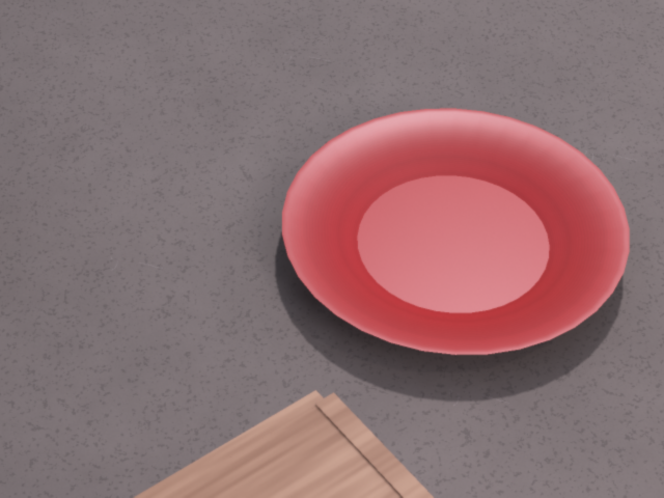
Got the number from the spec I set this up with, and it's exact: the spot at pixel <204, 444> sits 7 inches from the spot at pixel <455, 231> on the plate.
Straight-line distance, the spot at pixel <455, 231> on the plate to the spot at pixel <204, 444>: 7 inches.
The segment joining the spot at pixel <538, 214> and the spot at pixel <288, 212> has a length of 5.1 inches.
